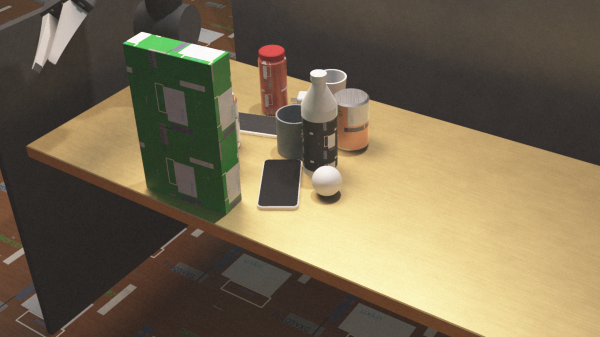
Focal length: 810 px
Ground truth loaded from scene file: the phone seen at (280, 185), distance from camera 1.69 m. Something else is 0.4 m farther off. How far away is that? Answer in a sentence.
That would be 2.09 m.
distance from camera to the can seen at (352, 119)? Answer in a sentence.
In camera coordinates, the can seen at (352, 119) has a depth of 1.75 m.
